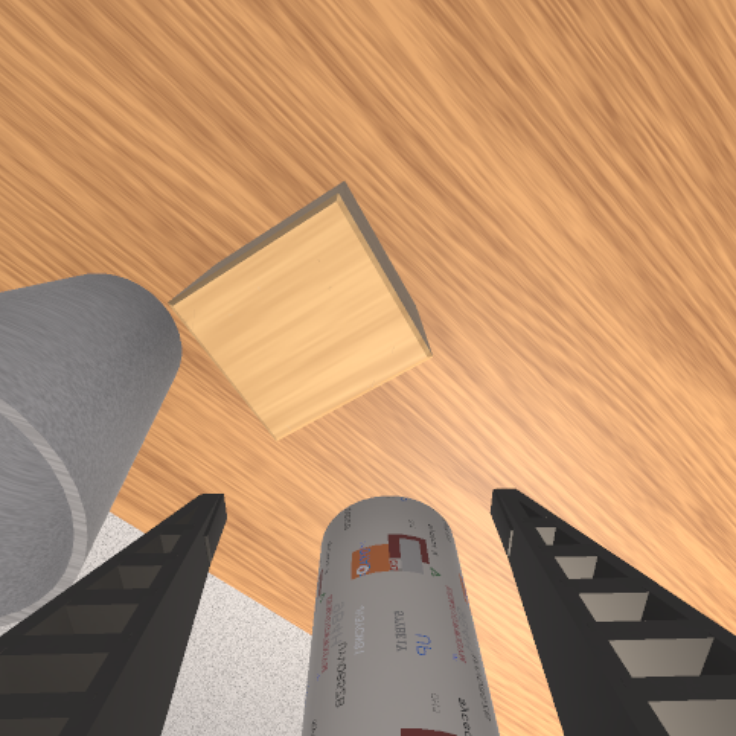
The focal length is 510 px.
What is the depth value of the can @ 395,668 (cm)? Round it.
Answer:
15
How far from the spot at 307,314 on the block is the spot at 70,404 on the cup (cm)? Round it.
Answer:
6
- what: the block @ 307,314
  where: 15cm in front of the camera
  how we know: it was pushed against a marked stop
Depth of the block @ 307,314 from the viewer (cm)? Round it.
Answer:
15
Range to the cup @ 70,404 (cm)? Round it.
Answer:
12
